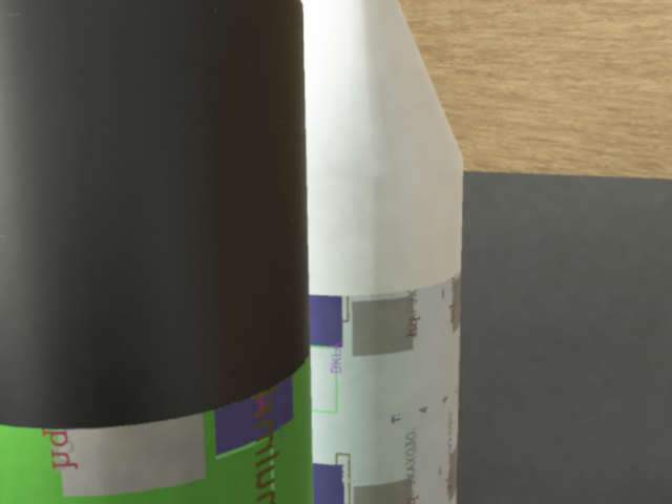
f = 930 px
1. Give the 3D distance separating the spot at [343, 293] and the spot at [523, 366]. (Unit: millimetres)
Approx. 387 mm.
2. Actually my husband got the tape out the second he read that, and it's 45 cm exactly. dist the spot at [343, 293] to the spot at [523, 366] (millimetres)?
450 mm.
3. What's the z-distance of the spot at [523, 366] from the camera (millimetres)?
Approx. 741 mm.
